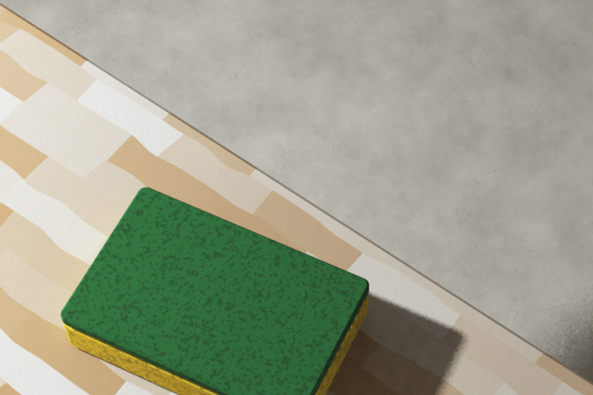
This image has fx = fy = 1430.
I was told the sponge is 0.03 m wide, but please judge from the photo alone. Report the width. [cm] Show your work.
Depth ≈ 58.2 cm
Opposite edges: (177, 392), (251, 230)
Size in the image = √((251 - 177)² + (392 - 230)²) = 178 px
True size = depth × size in the image / focal length = 58.2 × 178 / 1430 = 7.2 cm
